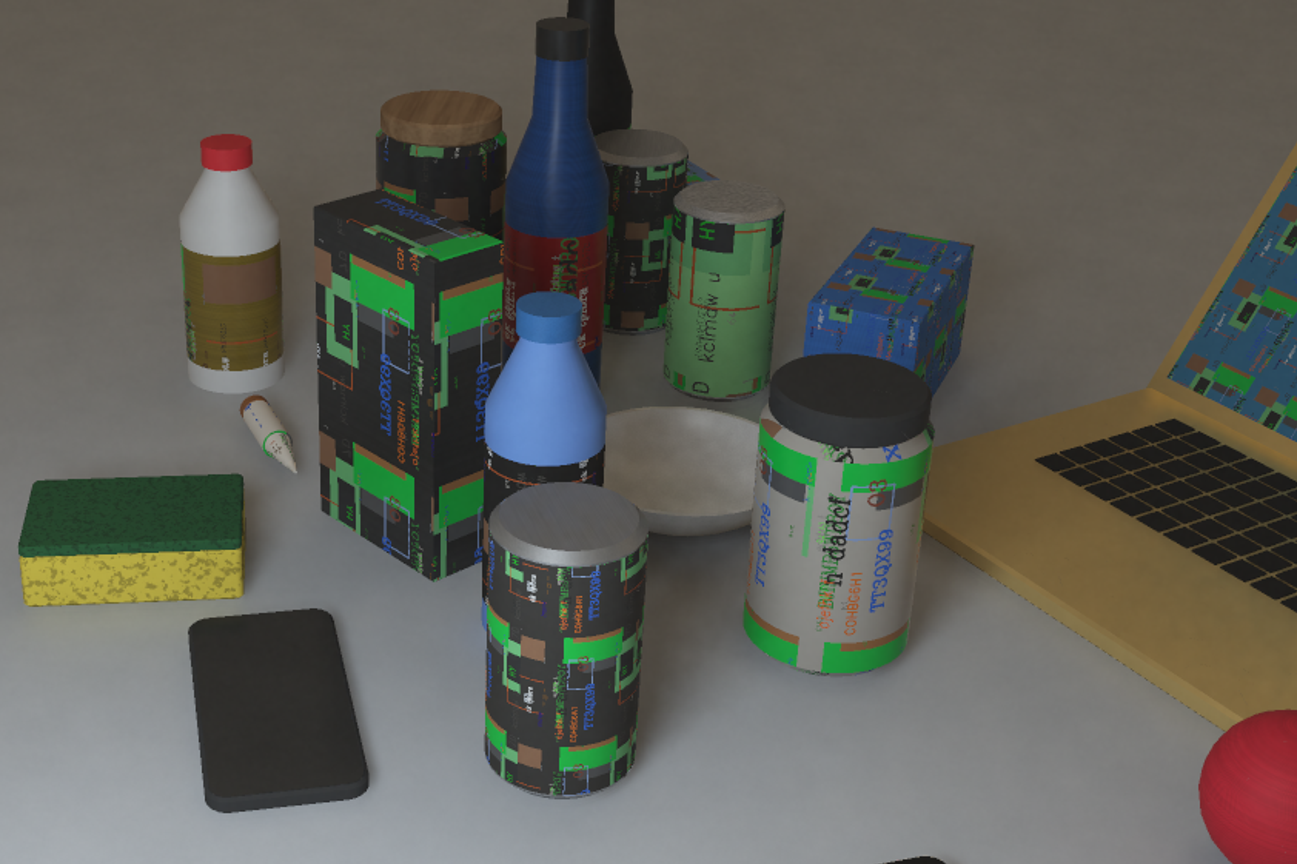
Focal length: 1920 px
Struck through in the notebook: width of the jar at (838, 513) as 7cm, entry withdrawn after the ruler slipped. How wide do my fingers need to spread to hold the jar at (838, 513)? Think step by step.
Distance ~ 88.2 cm
Edge pixels: (754, 507), (921, 522)
Size in pixels = sqrt((921 - 754)**2 + (522 - 507)**2) = 168 px
Actual size = distance * size in pixels / focal length = 88.2 * 168 / 1920 = 7.7 cm
